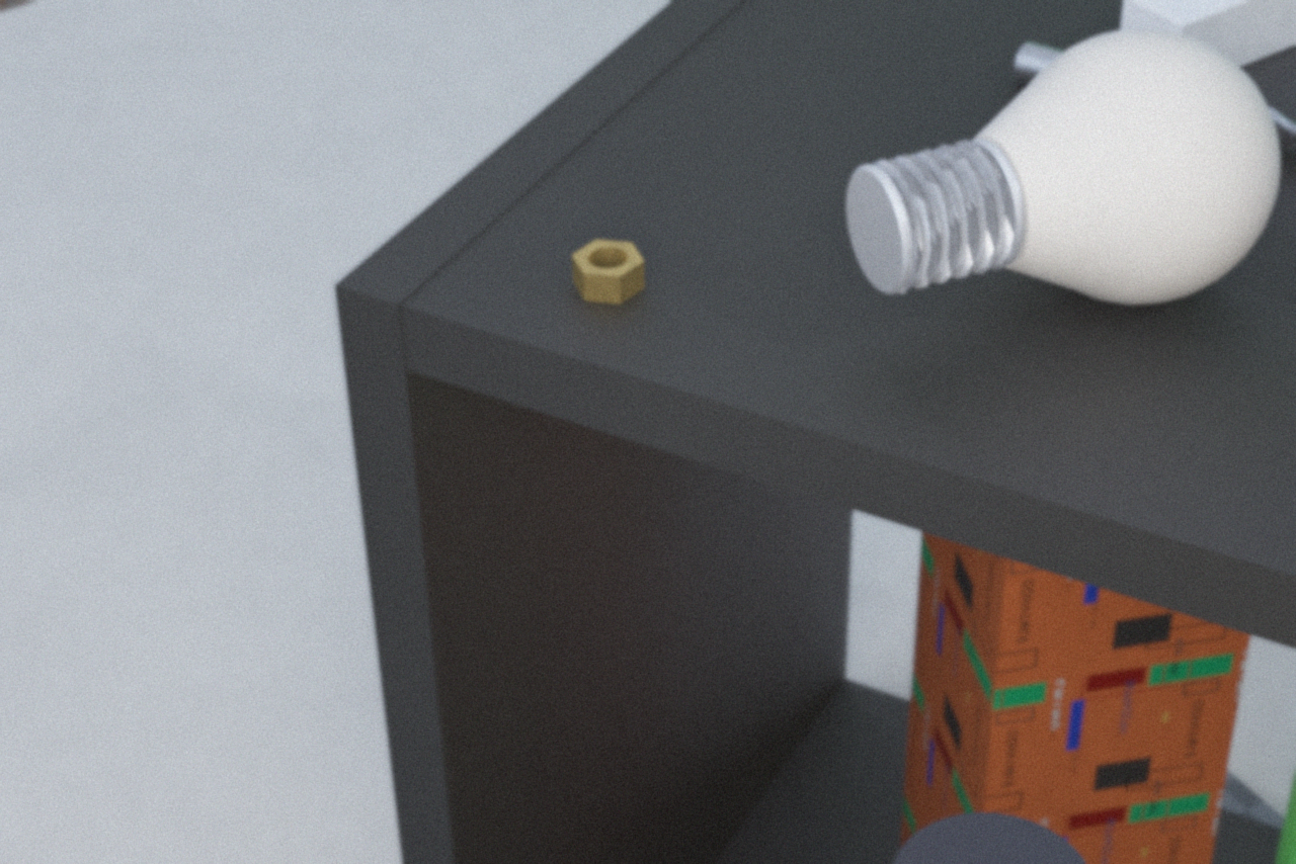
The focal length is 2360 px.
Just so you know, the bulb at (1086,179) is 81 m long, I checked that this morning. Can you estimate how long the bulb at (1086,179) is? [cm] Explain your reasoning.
81 m can't be right, so I'll go by the picture.
Distance from the camera: about 44.6 cm
Edges: (885, 293), (1265, 103)
Apparent size = sqrt((1265 - 885)^2 + (293 - 103)^2) = 425 px
True size = distance from the camera * apparent size / focal length = 44.6 * 425 / 2360 = 8.0 cm
